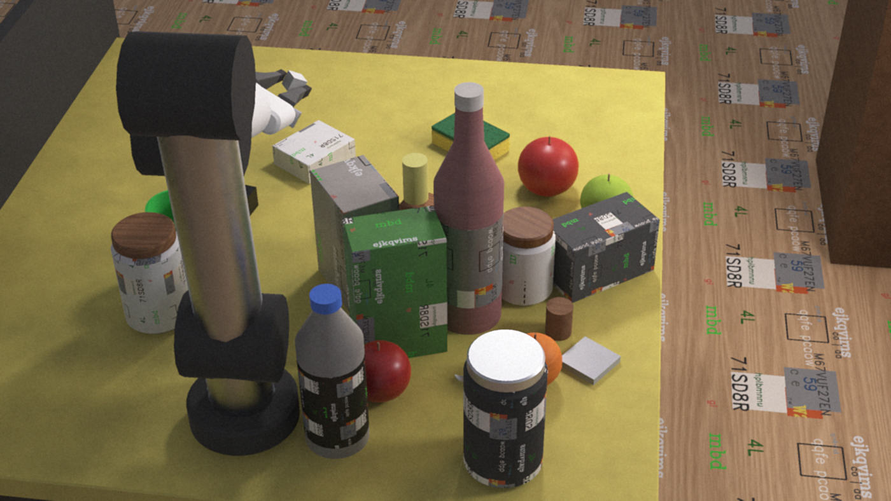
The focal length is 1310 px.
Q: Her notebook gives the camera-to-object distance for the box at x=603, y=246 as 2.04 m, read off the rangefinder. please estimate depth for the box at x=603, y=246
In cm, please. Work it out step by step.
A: Distance ≈ 204.0 cm (given)
There's nothing to calculate: the depth is 204.0 cm.
